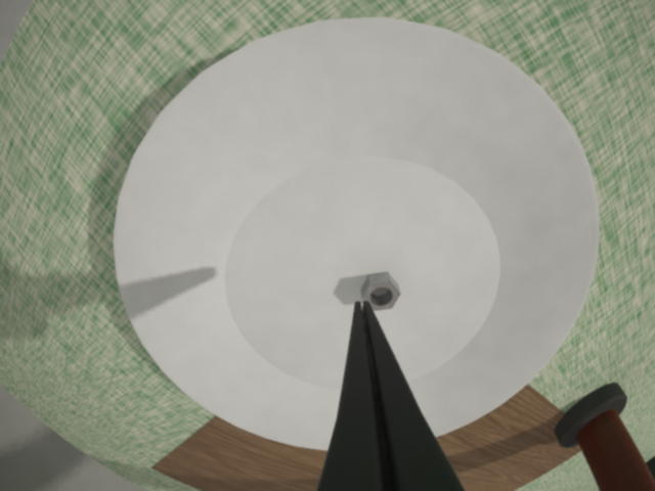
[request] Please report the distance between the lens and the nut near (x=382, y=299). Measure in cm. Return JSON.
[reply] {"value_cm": 15.4}
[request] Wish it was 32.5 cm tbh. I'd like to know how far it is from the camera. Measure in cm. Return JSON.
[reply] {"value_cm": 15.4}
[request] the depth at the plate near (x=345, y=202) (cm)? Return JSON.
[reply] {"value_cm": 13.6}
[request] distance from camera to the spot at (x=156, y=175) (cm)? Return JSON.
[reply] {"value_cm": 11.6}
